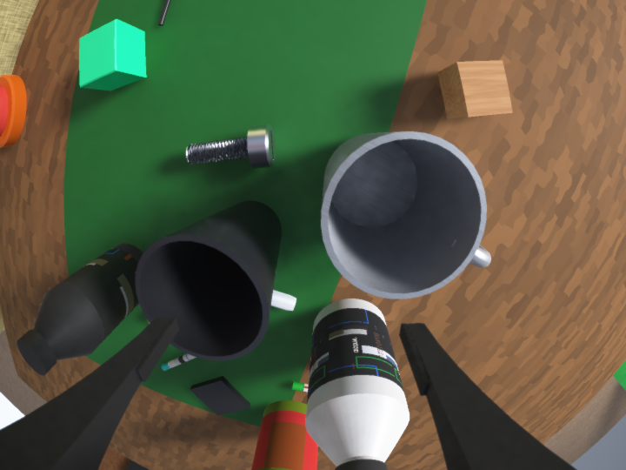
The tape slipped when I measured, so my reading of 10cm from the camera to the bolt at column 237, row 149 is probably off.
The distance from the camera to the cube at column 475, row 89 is 16cm.
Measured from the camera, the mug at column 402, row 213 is 22cm away.
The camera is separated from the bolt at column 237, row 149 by 19cm.
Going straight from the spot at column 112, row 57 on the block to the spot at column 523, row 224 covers 36cm.
